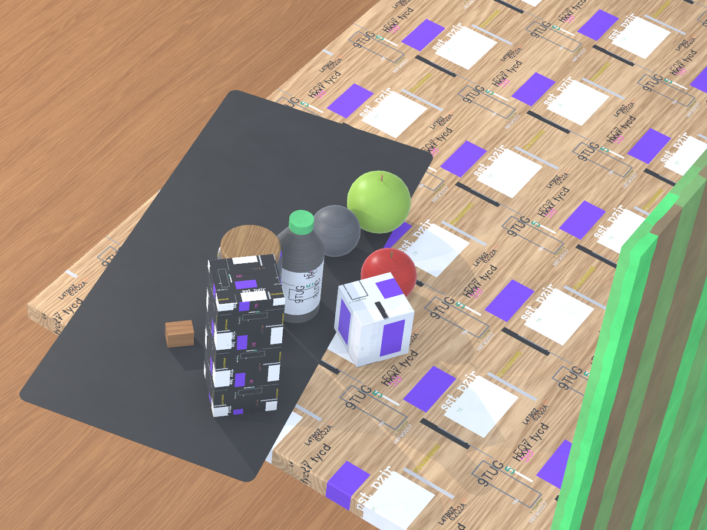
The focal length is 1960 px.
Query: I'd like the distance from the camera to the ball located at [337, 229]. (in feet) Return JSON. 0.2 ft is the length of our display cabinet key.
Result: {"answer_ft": 8.2}
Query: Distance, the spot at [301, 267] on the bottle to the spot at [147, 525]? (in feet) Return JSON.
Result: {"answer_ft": 2.4}
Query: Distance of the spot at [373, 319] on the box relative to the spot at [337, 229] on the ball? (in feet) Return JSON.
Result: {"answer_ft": 0.6}
